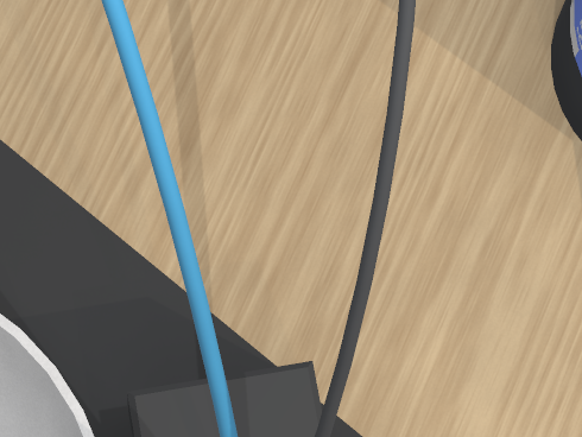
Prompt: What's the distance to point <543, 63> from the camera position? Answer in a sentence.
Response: The camera sees point <543, 63> at a depth of 832 mm.

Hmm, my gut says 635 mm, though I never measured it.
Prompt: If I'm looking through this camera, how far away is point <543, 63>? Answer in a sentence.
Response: The scene depth at point <543, 63> is 832 mm.

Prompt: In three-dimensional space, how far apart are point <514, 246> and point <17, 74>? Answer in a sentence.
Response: The direct distance between point <514, 246> and point <17, 74> works out to 172 mm.

